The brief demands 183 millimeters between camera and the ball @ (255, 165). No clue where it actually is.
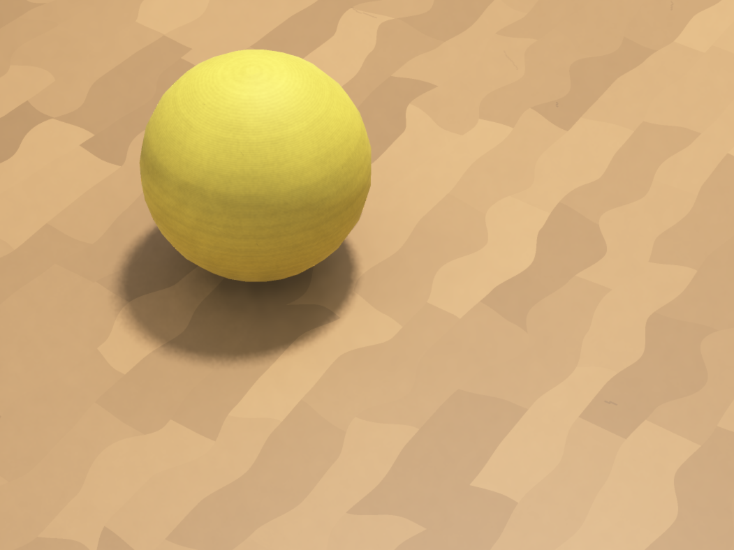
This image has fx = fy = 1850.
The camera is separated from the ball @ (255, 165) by 424 millimeters.
